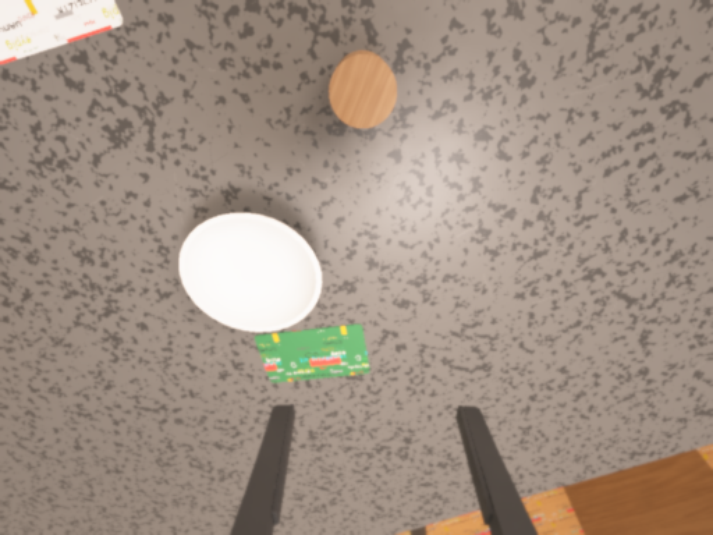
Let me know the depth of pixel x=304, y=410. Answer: 35.1 cm
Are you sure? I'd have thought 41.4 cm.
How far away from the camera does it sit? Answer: 35.1 cm
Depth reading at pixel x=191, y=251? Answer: 24.2 cm
